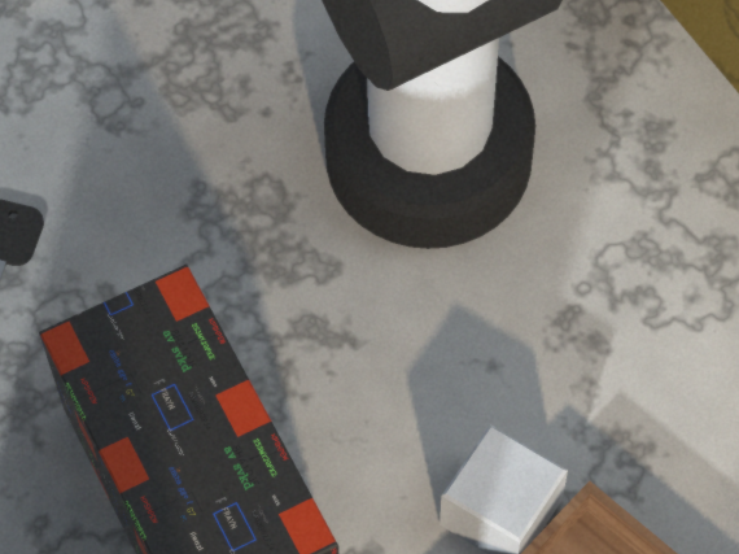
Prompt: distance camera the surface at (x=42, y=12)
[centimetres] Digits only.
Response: 103

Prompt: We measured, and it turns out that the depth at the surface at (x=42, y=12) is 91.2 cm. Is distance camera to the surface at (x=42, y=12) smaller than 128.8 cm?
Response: Yes

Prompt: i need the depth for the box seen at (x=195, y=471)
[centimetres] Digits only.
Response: 75.7

